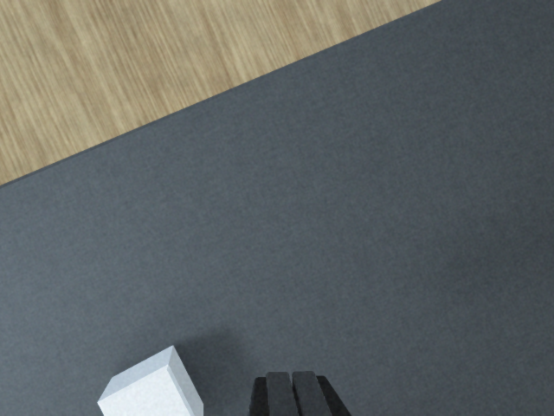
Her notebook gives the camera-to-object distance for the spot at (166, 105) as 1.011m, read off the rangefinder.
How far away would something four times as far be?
4.044m
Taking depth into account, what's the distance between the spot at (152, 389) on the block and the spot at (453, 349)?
0.161m
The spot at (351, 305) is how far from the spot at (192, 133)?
0.124m
